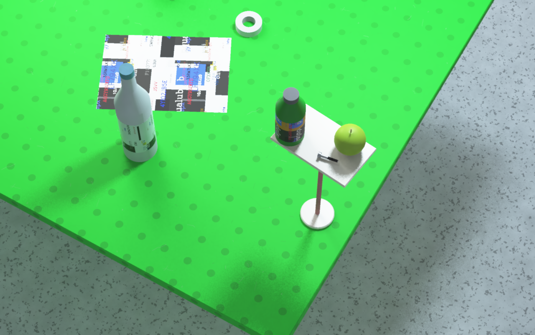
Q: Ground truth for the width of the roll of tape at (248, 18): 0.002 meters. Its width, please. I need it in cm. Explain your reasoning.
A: 0.002 meters can't be right, so I'll go by the picture.
Depth: about 269.0 cm
Edges: (235, 24), (261, 24)
Size in pixels = 261 - 235 = 26 px
Focal length: about 1140 px
Actual size = depth * size in pixels / focal length = 269.0 * 26 / 1140 = 6.1 cm
